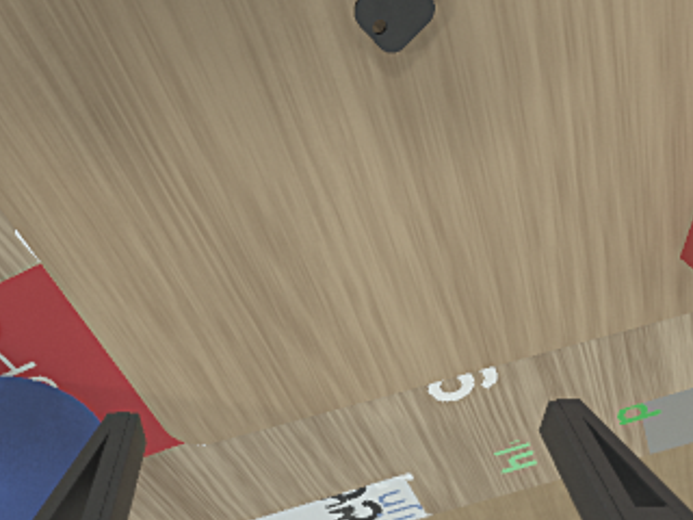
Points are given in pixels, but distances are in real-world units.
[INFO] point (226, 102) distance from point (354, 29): 4 cm
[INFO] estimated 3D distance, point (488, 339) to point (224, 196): 12 cm
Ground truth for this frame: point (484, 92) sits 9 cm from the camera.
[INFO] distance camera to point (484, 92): 9 cm
